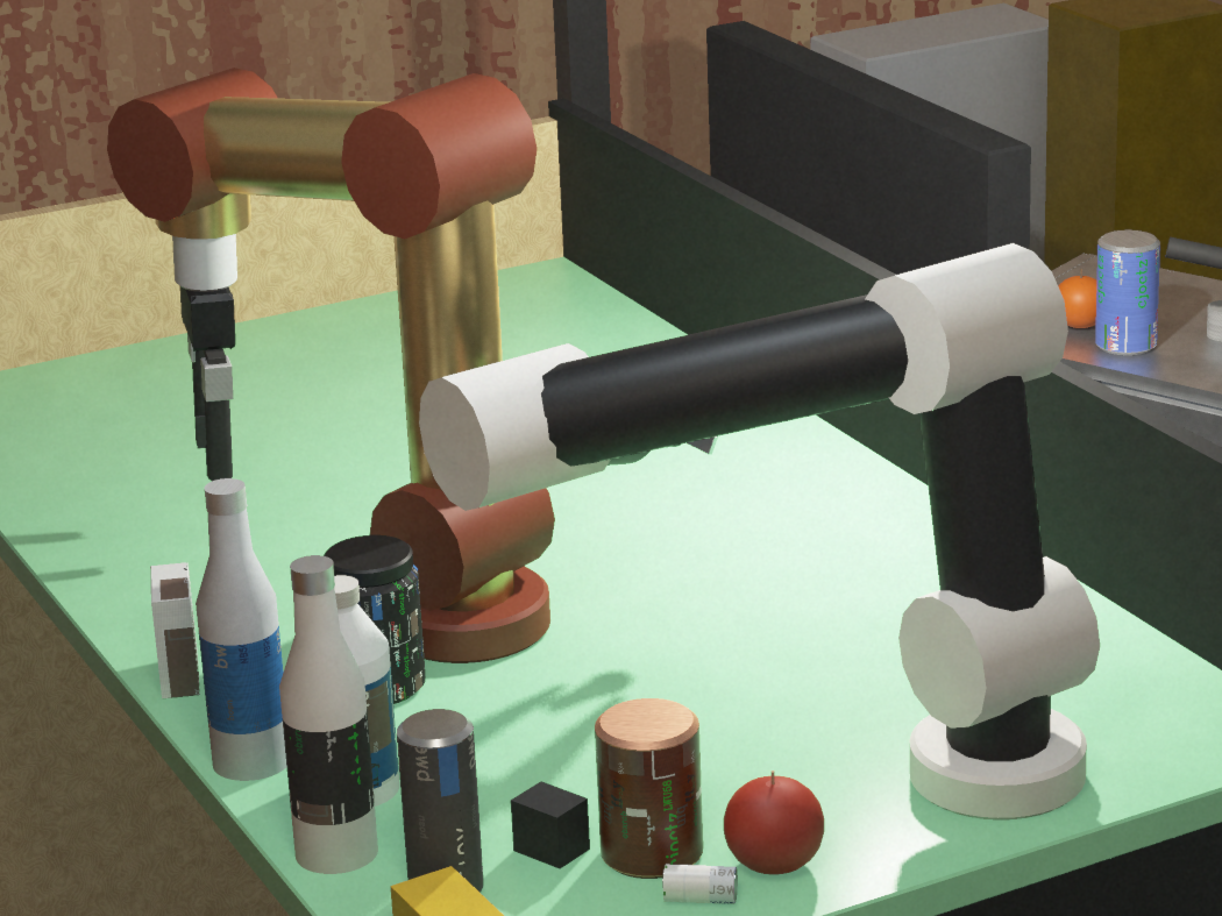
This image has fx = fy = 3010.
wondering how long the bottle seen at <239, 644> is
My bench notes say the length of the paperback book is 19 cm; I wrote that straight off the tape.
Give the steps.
Distance from the camera ≈ 225.3 cm
Opposite edges: (224, 478), (253, 778)
Size in the image = √((253 - 224)² + (778 - 478)²) = 301 px
Actual size = distance from the camera · size in the image / focal length = 225.3 · 301 / 3010 = 22.5 cm
